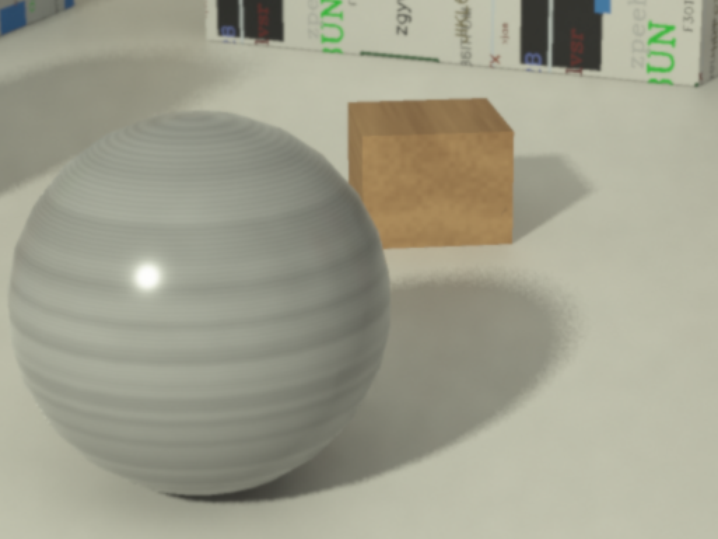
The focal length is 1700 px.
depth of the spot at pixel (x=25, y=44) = 63.6 centimetres.
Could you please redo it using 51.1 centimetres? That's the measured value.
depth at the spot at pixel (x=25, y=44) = 51.1 centimetres.
